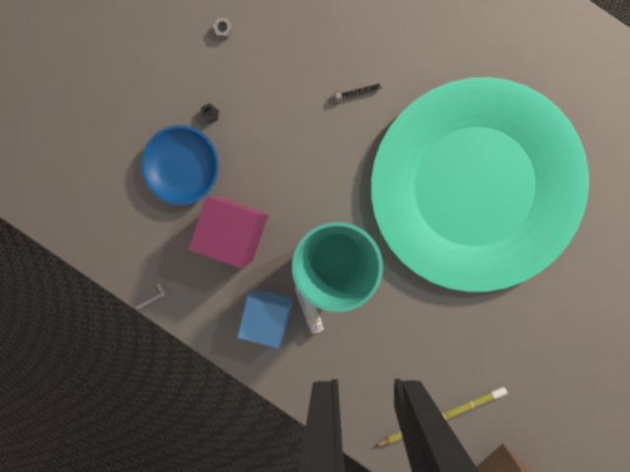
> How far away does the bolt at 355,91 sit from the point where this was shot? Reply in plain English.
The range from the camera to the bolt at 355,91 is 39.3 cm.
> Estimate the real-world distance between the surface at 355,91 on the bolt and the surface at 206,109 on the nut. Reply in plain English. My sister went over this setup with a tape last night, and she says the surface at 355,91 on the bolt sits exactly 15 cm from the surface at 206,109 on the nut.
In the real scene, the surface at 355,91 on the bolt and the surface at 206,109 on the nut are separated by 15 cm, point to point.
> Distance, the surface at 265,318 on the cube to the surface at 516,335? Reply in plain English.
A straight line from the surface at 265,318 on the cube to the surface at 516,335 would be 25.4 cm long.
